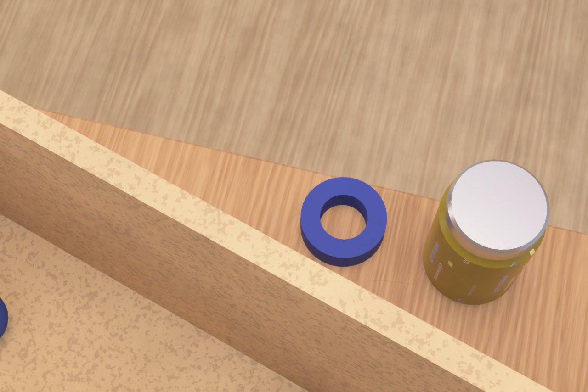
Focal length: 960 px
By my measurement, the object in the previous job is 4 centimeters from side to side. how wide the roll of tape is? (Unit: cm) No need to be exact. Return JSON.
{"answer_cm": 6}
